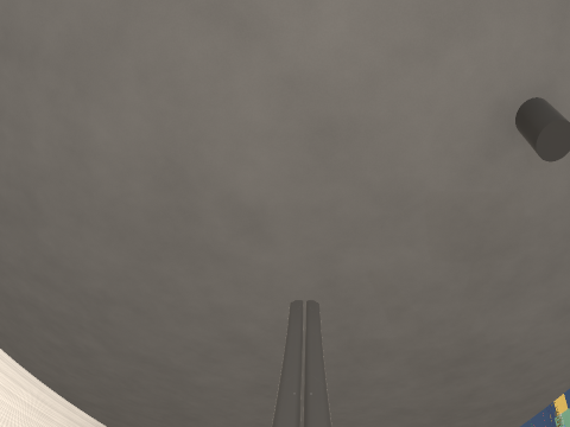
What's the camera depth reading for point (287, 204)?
approximately 23.4 centimeters
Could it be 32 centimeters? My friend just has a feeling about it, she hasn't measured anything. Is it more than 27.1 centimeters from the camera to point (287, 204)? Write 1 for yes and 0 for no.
0
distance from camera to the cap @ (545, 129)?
approximately 14.5 centimeters
